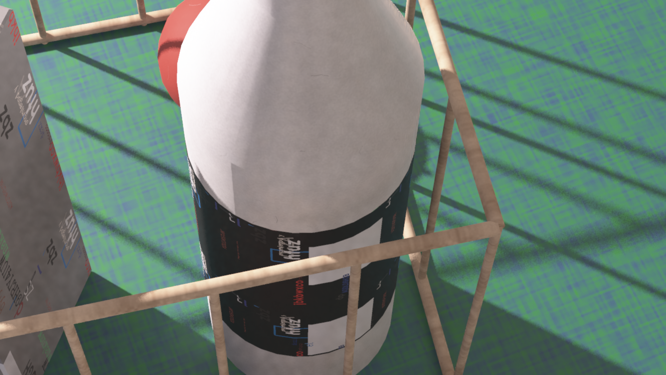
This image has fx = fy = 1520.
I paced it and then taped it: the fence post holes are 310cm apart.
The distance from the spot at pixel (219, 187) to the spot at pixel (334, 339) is 11.7cm.
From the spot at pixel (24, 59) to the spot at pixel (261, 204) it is 9.1cm.
